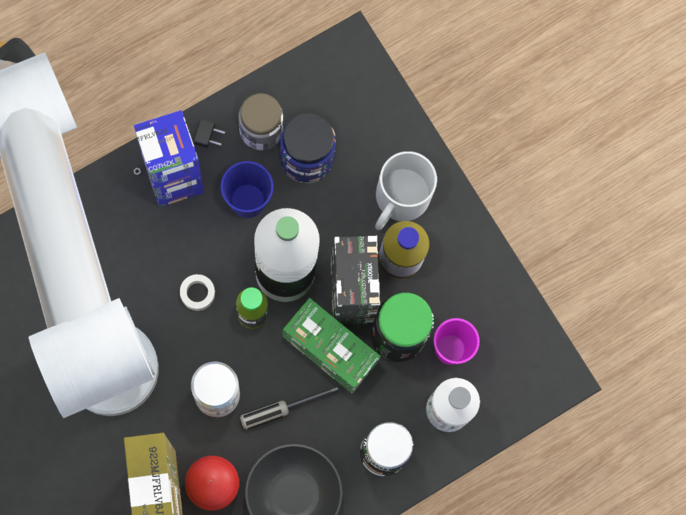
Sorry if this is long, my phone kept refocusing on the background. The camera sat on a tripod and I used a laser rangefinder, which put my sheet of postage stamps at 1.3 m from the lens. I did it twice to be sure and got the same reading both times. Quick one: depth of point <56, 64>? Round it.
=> 3.4 m
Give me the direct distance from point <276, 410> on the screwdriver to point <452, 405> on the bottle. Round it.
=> 0.3 m
